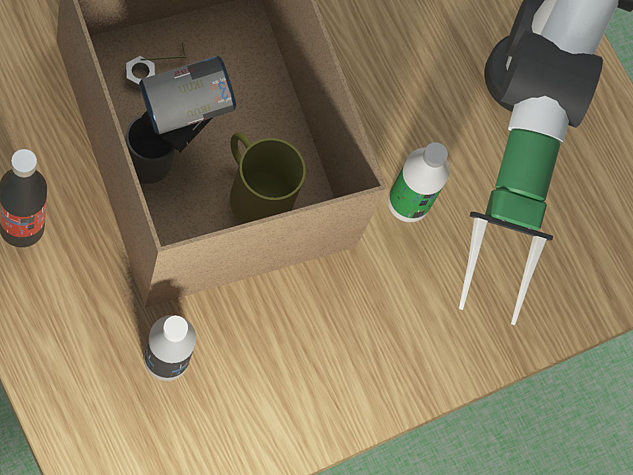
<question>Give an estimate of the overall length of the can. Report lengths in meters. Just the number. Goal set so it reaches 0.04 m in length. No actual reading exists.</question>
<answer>0.11</answer>
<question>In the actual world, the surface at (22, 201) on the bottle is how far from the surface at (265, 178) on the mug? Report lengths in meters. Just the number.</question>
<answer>0.37</answer>
